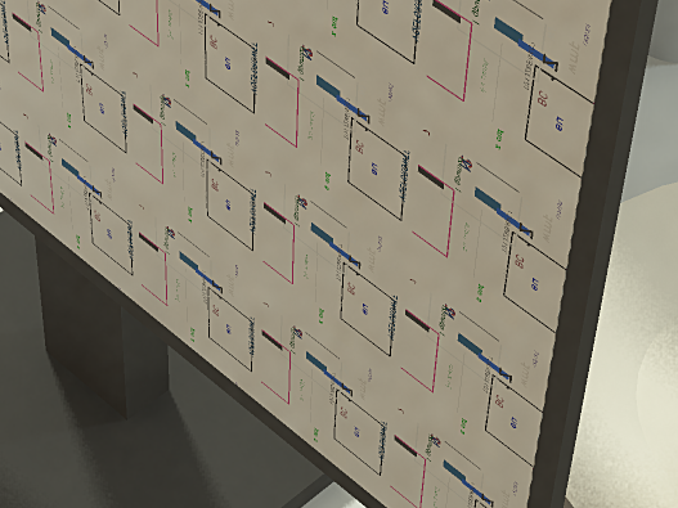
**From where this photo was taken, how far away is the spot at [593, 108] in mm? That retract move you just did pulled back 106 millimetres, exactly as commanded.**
~596 millimetres.

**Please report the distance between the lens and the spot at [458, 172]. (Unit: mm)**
~658 millimetres.

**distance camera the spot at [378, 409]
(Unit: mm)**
~770 millimetres.

